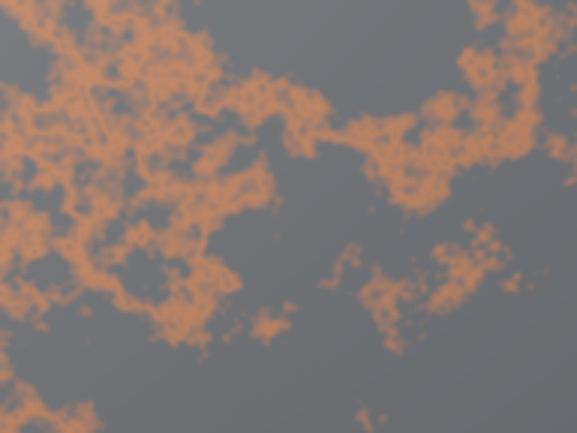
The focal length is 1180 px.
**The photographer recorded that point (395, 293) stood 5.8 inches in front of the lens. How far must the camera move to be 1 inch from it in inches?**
4.8 inches

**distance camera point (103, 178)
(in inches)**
5.5 inches

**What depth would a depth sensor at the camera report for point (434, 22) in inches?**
5.3 inches

